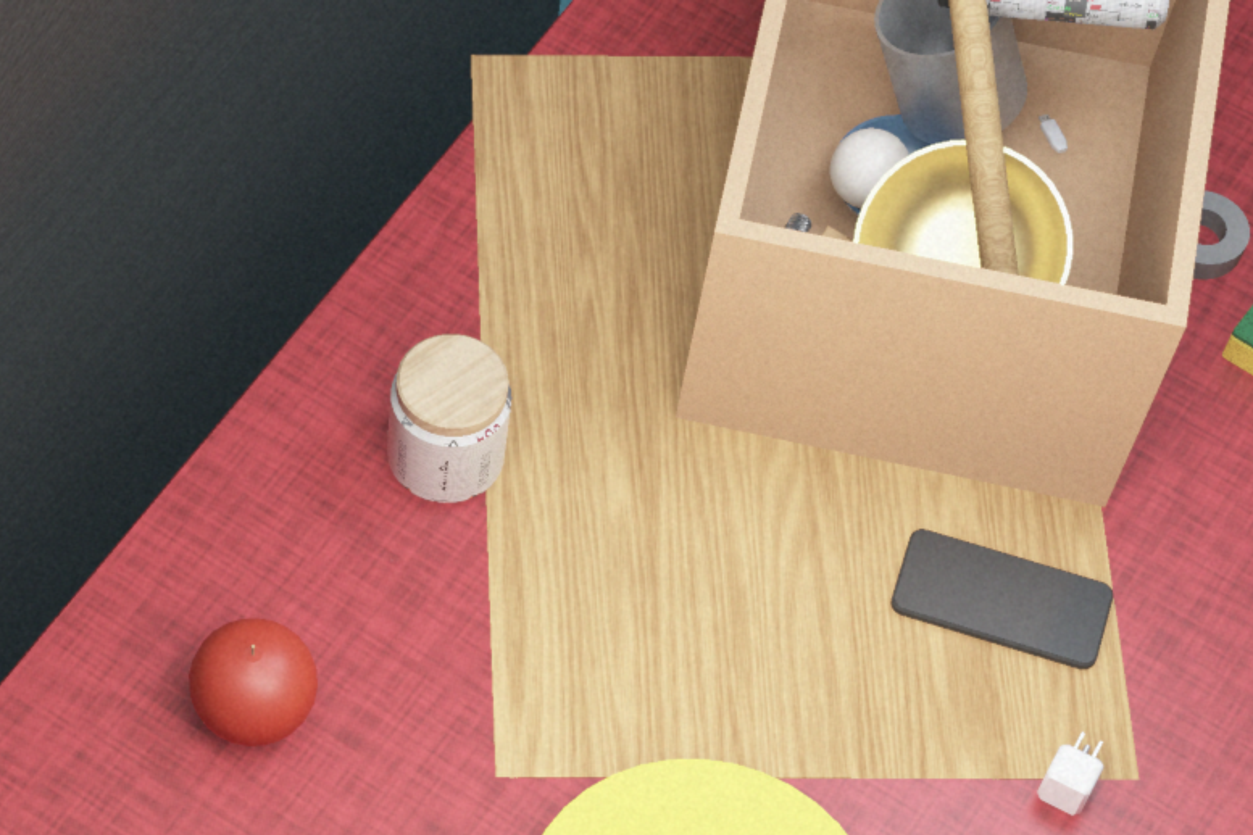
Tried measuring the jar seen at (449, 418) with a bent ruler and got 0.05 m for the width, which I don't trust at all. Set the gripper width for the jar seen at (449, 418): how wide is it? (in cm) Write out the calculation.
Depth: about 214.8 cm
Endpoints: (389, 414), (506, 422)
Size in the image = sqrt((506 - 389)^2 + (422 - 414)^2) = 117 px
Focal length: about 3230 px
Physical size = depth * size in the image / focal length = 214.8 * 117 / 3230 = 7.8 cm
